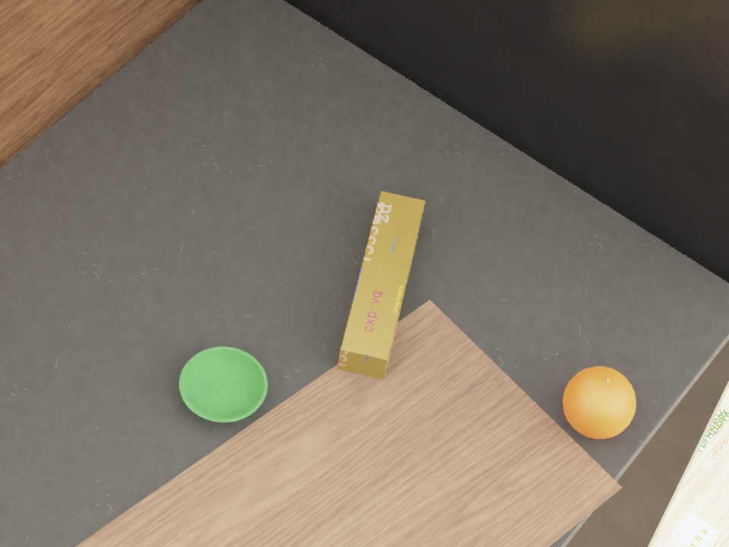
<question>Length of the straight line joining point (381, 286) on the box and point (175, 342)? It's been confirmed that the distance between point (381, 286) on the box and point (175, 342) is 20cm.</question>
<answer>I'll go with the given 20cm.</answer>
